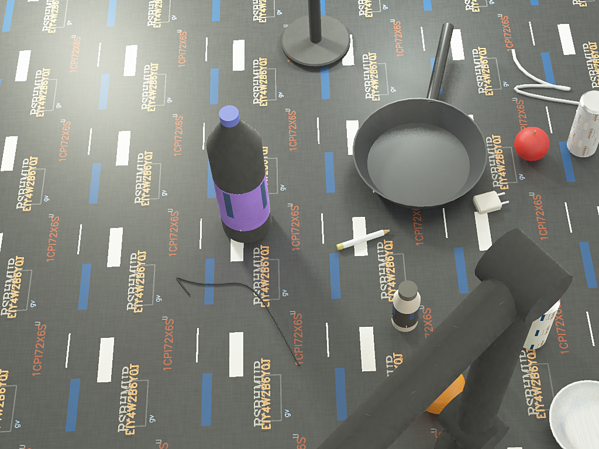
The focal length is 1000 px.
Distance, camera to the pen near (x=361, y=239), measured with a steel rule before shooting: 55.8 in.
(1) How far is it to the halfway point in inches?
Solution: 27.9
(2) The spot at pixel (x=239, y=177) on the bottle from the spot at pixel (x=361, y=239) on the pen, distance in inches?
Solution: 8.8
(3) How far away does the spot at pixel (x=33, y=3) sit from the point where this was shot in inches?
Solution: 66.9
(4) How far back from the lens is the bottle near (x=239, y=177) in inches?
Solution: 50.8
